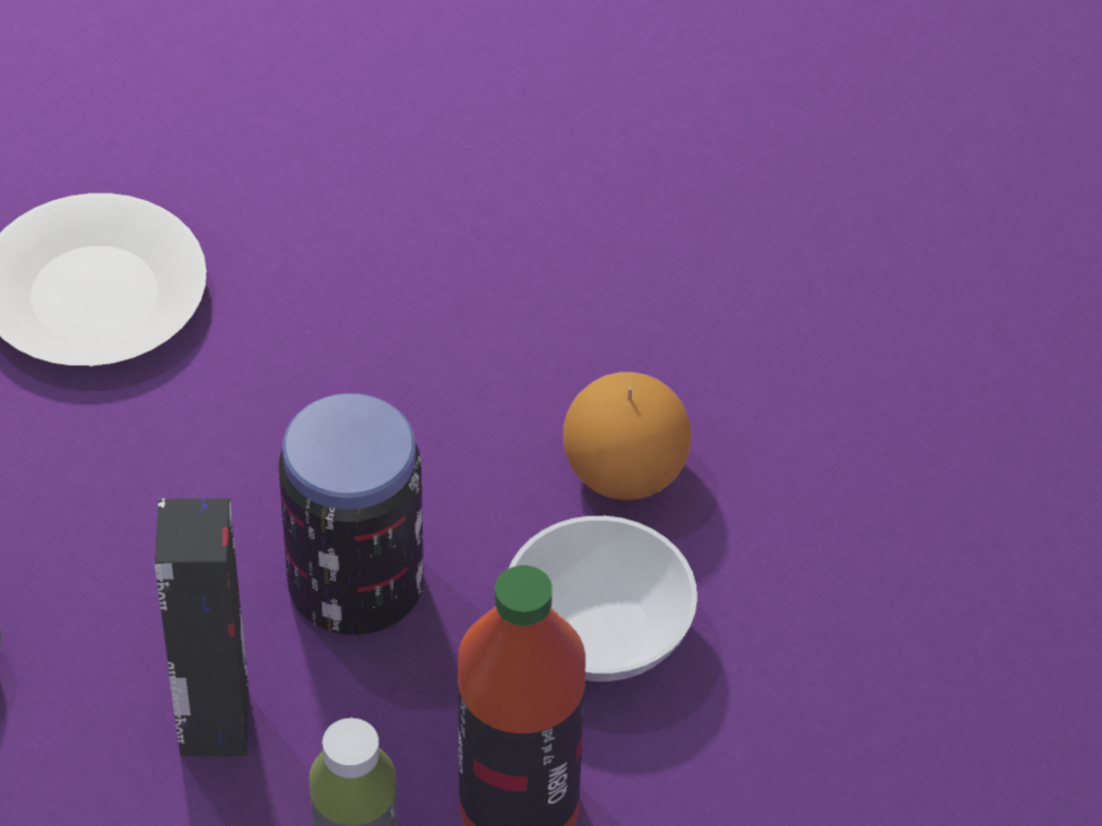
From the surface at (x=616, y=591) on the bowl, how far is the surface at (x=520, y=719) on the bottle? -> Roughly 23 cm.
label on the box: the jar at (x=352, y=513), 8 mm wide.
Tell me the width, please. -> About 8 cm, going by the photo. Is 8 mm a typo?
